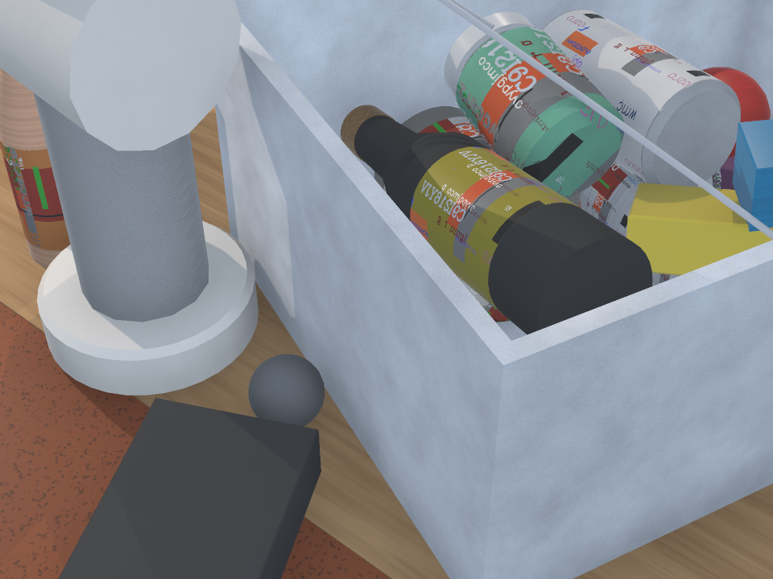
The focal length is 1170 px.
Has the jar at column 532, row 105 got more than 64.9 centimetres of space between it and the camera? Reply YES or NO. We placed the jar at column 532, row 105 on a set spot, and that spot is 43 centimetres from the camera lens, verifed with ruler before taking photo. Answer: NO
